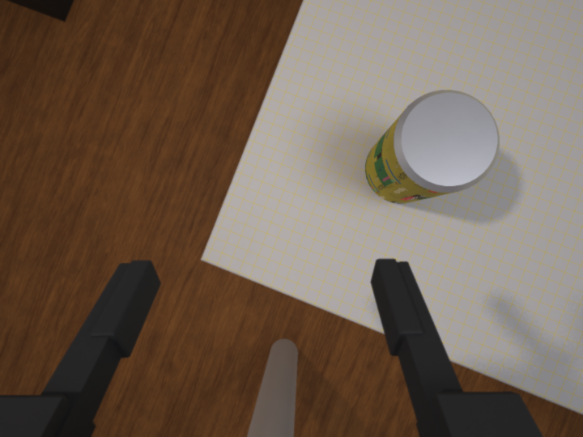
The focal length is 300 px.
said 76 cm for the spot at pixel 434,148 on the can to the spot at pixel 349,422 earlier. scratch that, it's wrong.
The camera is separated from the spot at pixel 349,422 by 96.2 cm.
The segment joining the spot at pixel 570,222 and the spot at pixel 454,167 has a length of 20.7 cm.
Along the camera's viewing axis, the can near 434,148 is 20.9 cm out.
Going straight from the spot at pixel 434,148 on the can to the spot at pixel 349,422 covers 103.7 cm.
